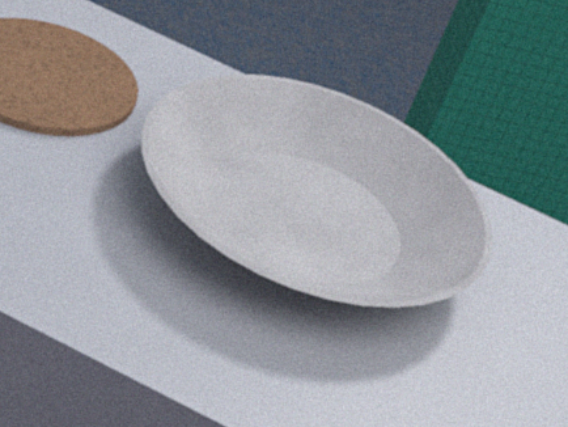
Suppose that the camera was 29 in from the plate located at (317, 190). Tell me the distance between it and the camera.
29 in

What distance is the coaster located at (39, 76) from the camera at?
29.1 in

